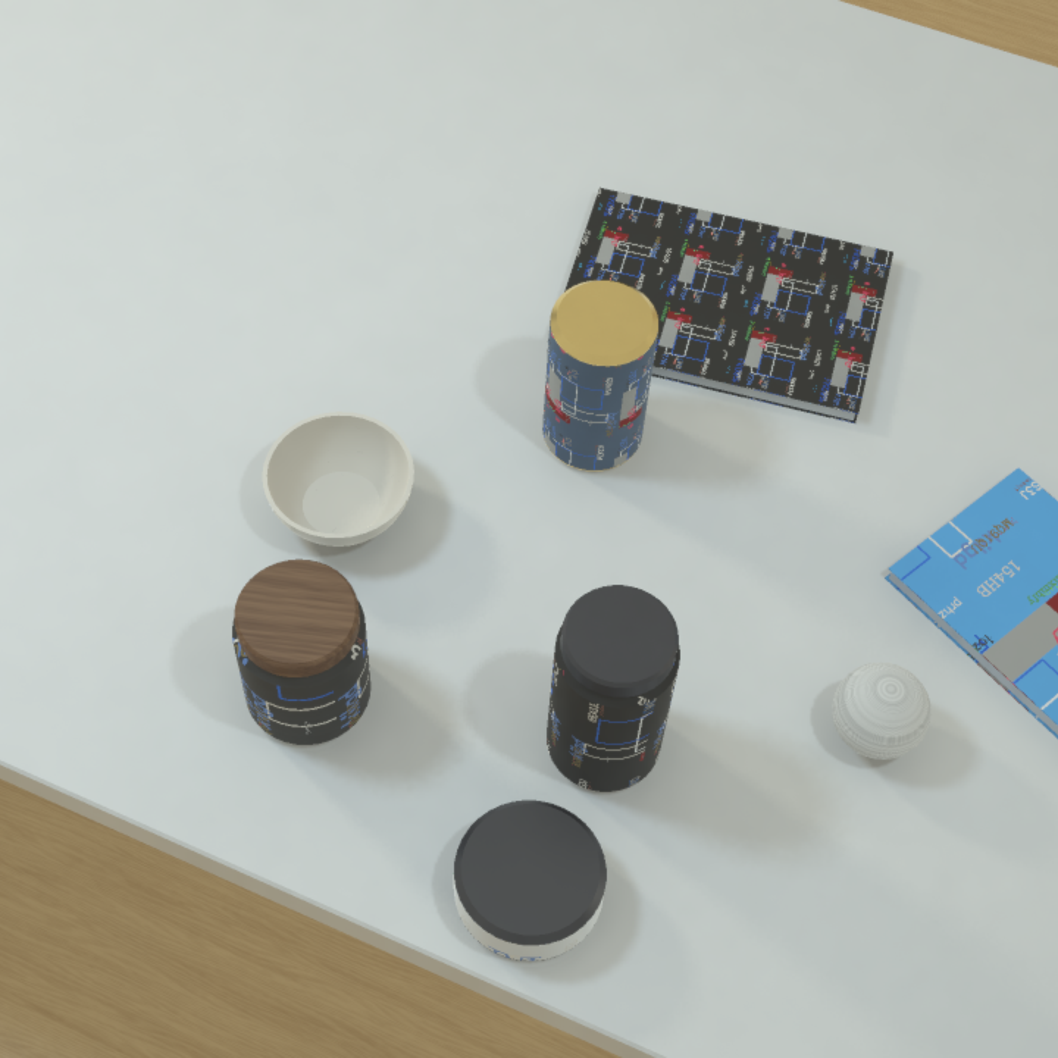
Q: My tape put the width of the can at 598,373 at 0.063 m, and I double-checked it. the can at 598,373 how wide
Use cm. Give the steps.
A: Physical span: about 6.3 cm (from the question)
No estimate is needed, so the answer is 6.3 cm.
